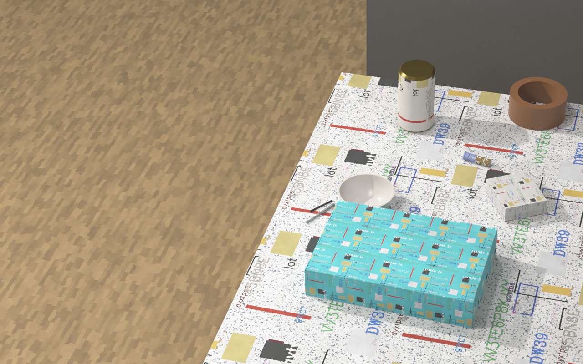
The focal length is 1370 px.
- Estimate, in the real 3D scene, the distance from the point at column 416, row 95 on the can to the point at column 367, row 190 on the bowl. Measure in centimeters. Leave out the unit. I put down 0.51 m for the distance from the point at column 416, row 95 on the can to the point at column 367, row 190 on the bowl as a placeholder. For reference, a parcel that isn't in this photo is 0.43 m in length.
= 21
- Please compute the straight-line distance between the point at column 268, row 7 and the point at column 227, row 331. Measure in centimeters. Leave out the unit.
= 270
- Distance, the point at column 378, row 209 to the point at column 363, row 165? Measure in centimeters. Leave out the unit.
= 20
